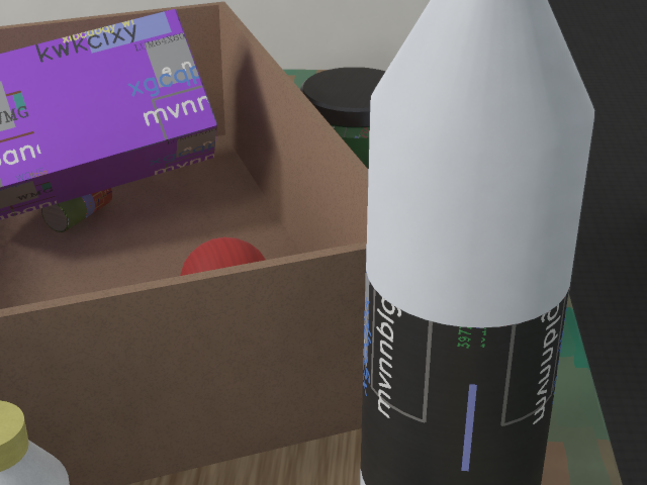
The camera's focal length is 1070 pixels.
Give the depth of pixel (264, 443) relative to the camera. 0.586 m or so.
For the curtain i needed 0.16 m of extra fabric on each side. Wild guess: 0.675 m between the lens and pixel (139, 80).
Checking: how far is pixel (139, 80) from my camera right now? Looks like 0.739 m.
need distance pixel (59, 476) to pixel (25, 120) Roughly 0.34 m.
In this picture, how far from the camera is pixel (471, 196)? Somewhere near 0.395 m.
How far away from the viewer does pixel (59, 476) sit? I'd say 0.446 m.
